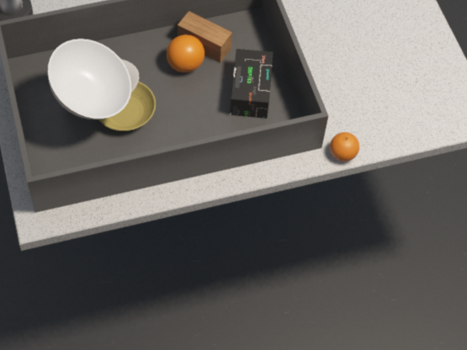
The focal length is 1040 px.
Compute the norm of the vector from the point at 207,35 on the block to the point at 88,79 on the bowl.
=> 0.28 meters
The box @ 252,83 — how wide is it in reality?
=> 0.07 meters
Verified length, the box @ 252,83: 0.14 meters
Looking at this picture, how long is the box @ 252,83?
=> 0.14 meters
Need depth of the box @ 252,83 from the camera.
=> 2.12 meters
